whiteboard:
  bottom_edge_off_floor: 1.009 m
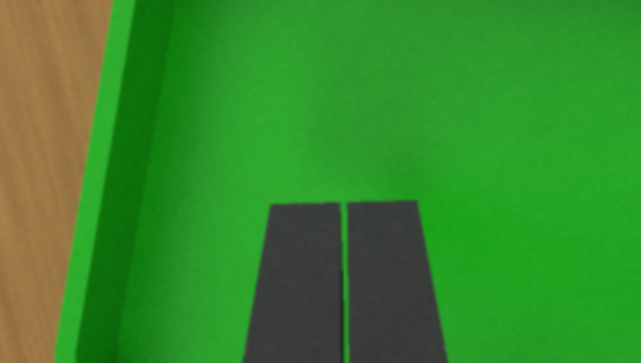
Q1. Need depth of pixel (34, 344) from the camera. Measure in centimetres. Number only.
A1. 19.8

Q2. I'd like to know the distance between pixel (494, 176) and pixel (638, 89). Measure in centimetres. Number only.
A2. 2.8

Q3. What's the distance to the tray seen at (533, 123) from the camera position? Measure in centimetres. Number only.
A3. 15.2

